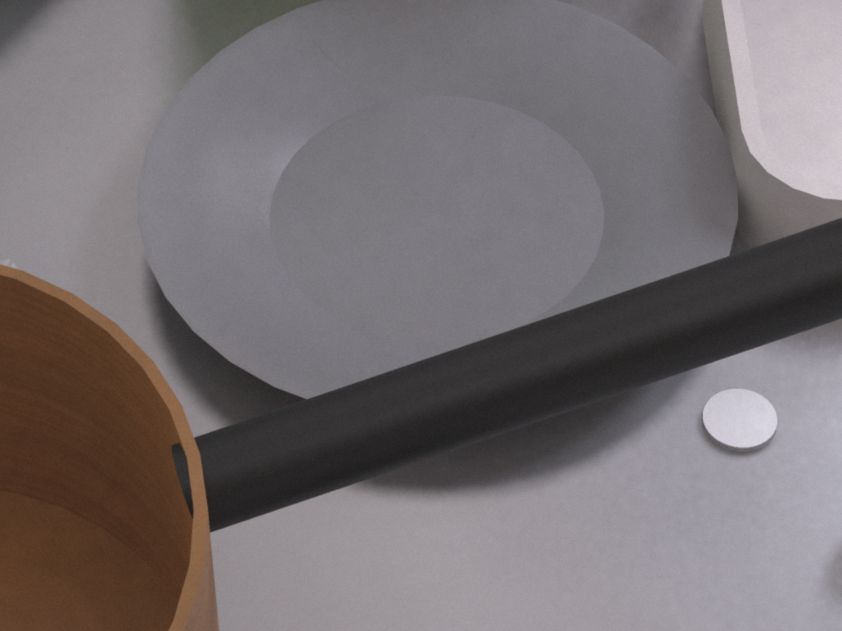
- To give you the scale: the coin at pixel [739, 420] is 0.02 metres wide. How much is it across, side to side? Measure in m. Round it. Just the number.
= 0.02
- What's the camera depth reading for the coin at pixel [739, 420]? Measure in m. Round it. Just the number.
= 0.59
